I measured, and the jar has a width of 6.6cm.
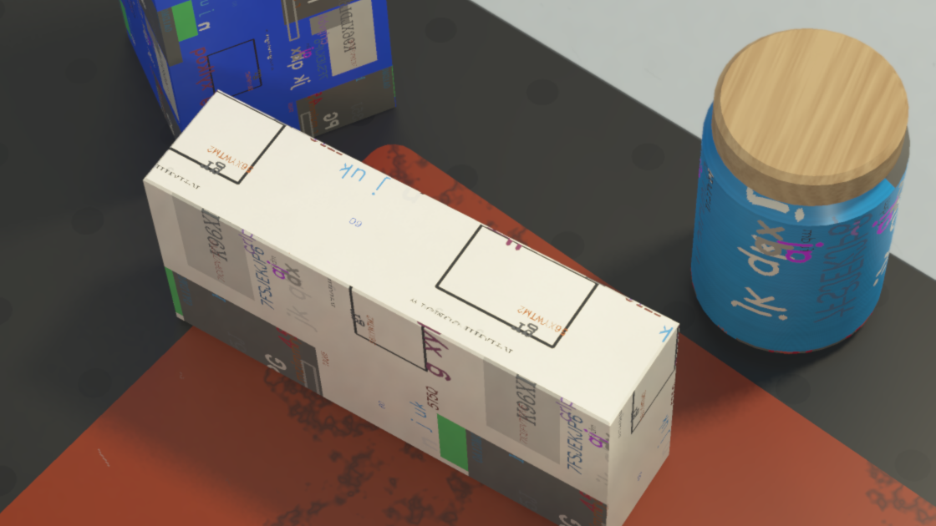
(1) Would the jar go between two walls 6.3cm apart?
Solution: Nope.
